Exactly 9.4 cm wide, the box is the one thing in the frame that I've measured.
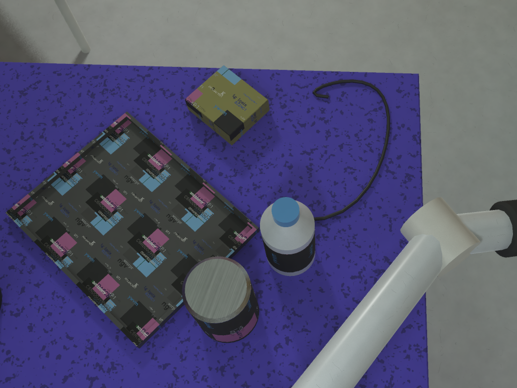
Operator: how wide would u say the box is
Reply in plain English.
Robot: 9.4 cm
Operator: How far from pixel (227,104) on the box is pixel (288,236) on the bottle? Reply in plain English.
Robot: I get 26.2 cm.
